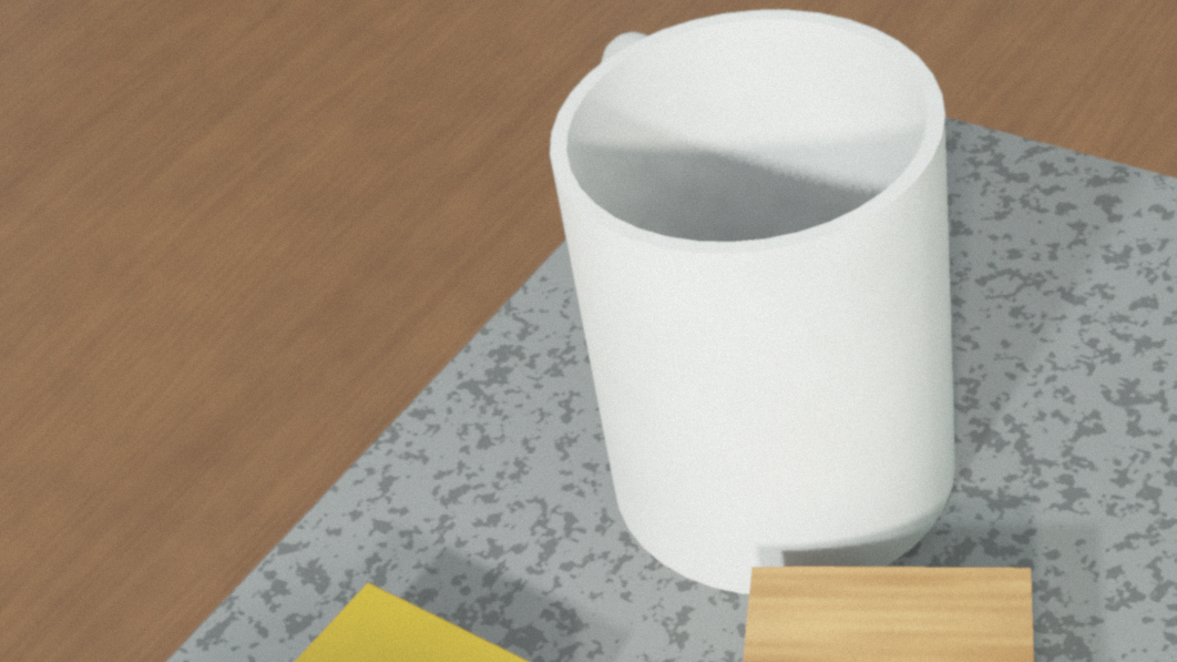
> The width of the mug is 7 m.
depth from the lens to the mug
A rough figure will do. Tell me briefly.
38 centimeters.
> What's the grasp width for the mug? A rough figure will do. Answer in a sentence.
About 7 centimeters, going by the photo. Is 7 m a typo?
